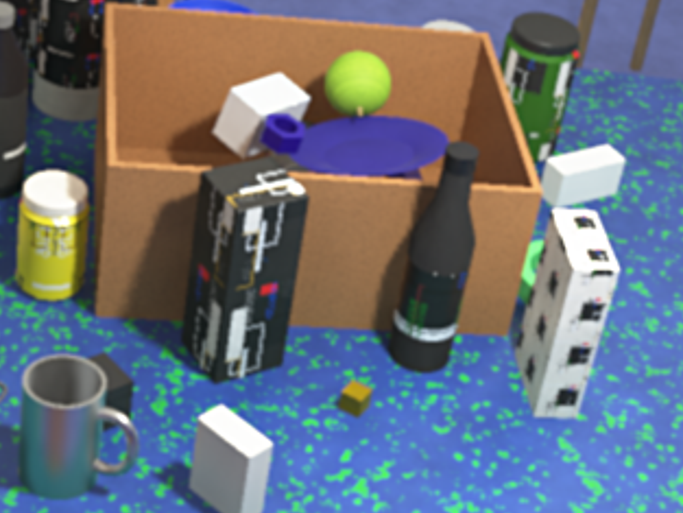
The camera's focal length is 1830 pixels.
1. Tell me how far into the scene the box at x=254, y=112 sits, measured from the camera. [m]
About 1.81 metres
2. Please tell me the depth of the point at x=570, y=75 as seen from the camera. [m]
About 2.01 metres
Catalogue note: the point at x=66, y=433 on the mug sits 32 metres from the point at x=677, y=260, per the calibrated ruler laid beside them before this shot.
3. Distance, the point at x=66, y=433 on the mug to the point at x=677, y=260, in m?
That 32 metres doesn't fit this picture. I'd estimate 0.76 metres.
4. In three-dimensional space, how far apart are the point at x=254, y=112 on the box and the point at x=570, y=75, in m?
About 0.39 metres
